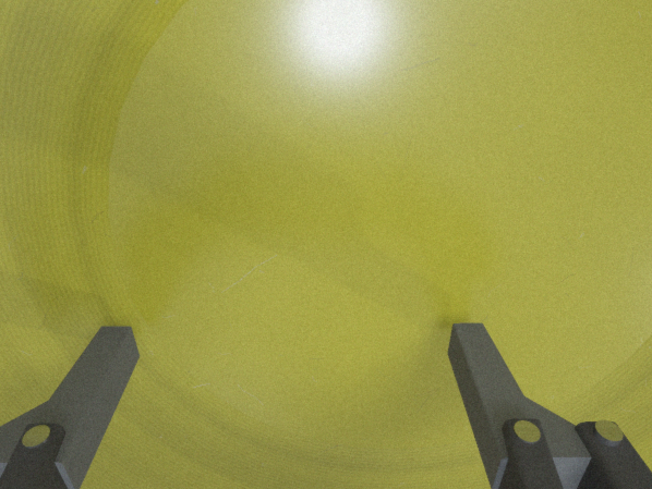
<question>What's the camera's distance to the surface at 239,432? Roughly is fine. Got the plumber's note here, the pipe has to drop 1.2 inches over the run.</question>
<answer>It's about 6 inches away.</answer>
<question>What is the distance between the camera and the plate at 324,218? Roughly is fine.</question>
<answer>4 inches from the camera.</answer>
